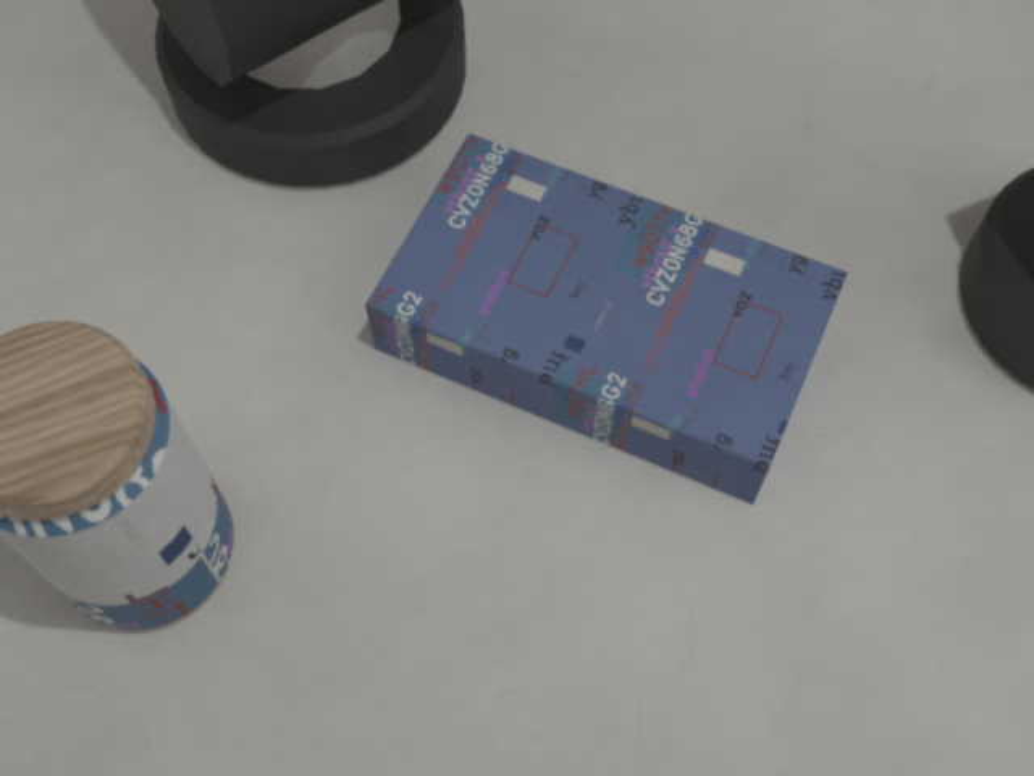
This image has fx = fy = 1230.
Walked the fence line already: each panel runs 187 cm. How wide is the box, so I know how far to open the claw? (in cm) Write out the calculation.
Distance ≈ 49.6 cm
Edge pixels: (553, 421), (643, 197)
Apparent span = √((643 - 553)² + (421 - 197)²) = 241 px
Real span = distance × apparent span / focal length = 49.6 × 241 / 1230 = 9.7 cm
